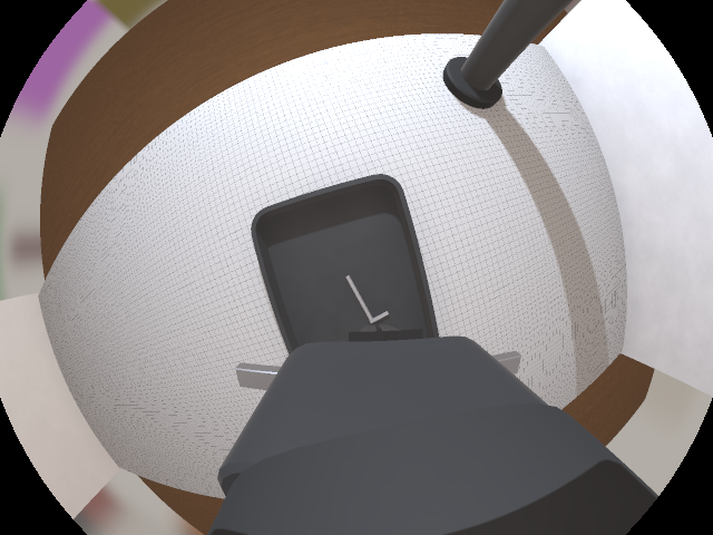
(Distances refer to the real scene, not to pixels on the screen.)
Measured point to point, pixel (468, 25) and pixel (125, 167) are 2420 mm apart.
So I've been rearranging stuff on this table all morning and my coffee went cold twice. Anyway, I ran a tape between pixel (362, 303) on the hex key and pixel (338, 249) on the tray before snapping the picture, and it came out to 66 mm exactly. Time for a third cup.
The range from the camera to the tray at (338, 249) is 258 mm.
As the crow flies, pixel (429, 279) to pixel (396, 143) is 166 mm.
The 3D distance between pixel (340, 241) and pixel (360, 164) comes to 92 mm.
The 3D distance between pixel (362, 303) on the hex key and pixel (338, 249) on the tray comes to 66 mm.
